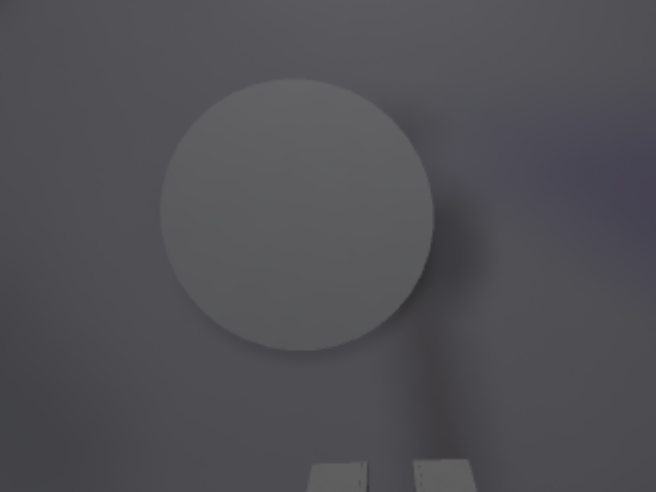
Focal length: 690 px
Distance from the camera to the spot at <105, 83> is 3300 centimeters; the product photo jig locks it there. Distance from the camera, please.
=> About 22.8 centimeters, going by the photo. Is 3300 centimeters a typo?
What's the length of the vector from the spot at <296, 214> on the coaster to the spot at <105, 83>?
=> 7.3 centimeters
